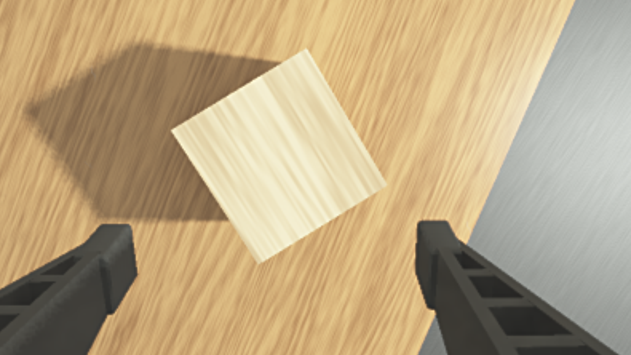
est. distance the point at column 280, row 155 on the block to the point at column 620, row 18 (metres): 0.216
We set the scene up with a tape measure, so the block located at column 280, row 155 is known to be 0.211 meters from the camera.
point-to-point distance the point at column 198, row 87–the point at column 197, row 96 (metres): 0.005
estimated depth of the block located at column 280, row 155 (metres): 0.211
